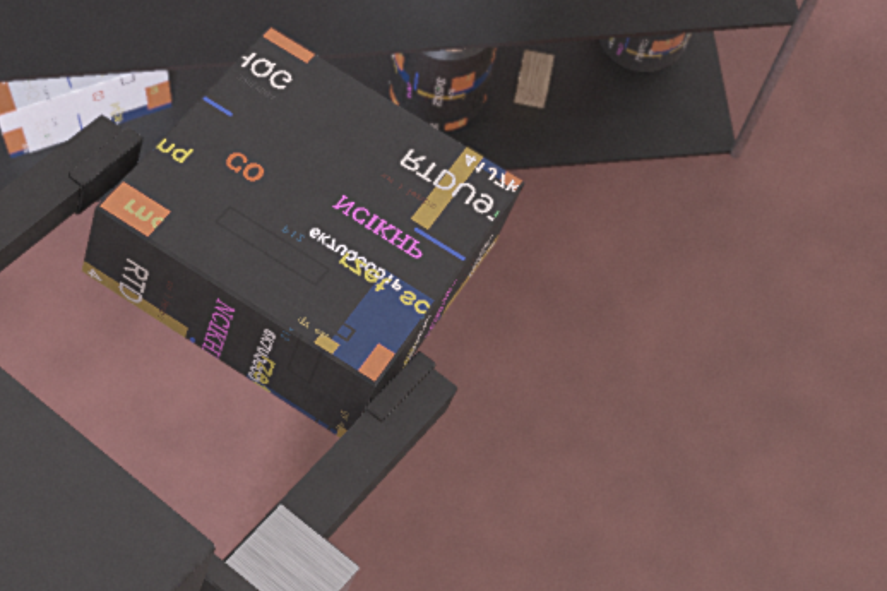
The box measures 3 inches across.
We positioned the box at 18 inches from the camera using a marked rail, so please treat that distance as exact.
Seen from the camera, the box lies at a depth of 18 inches.
